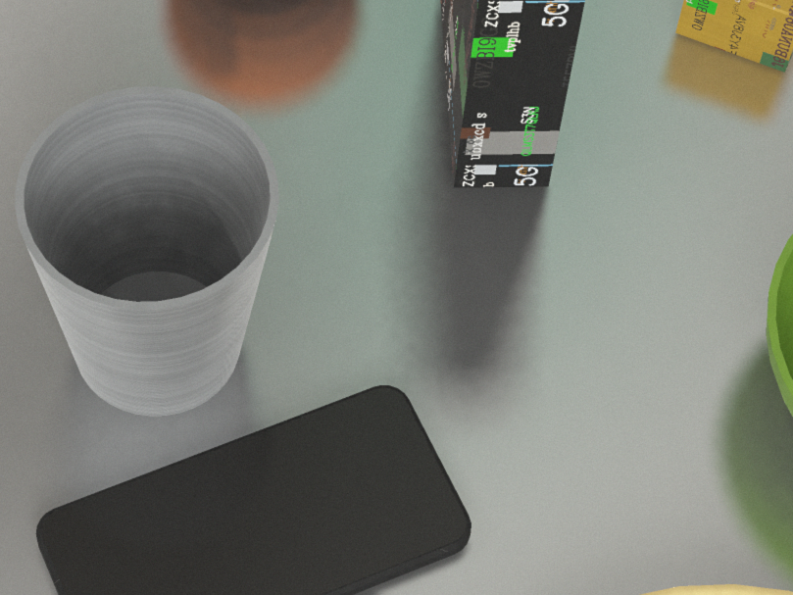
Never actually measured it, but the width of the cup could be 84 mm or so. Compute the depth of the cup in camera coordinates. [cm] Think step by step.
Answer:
Real span ≈ 8.4 cm
Endpoints: (47, 293), (277, 195)
Apparent span = √((277 - 47)² + (293 - 195)²) = 250 px
Focal length ≈ 2410 px
Distance from the camera = focal length · real span / apparent span = 2410 · 8.4 / 250 = 81.0 cm
